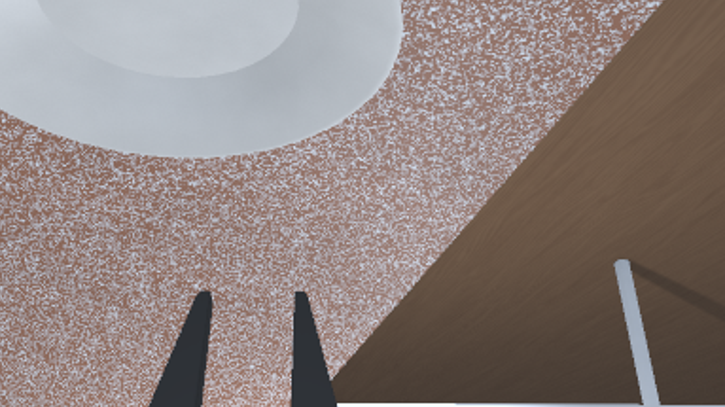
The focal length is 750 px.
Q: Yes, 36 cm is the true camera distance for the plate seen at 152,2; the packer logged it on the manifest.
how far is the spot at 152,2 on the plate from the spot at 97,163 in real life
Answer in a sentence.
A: From the spot at 152,2 on the plate to the spot at 97,163 it is 18.7 cm.
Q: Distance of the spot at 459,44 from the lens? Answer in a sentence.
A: In camera coordinates, the spot at 459,44 has a depth of 41.4 cm.
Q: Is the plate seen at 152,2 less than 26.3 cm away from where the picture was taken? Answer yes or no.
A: no
